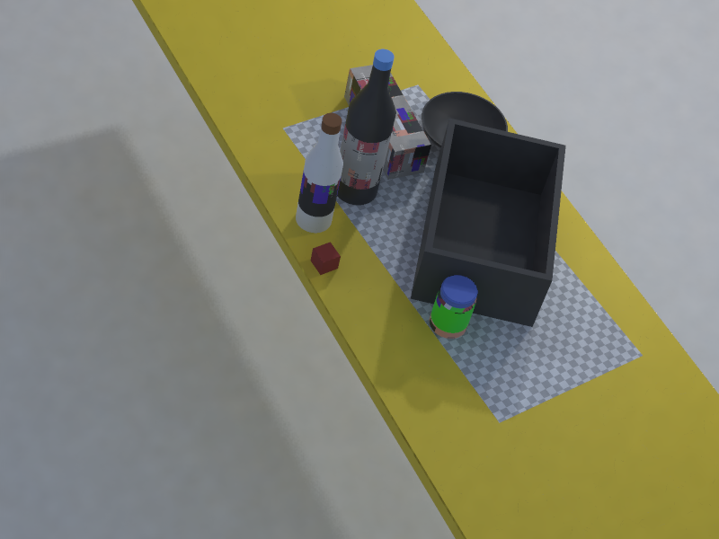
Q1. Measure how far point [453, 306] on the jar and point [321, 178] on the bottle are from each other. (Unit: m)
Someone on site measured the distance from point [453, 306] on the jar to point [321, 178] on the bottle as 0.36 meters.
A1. 0.36 meters

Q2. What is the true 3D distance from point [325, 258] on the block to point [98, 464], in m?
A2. 0.91 meters

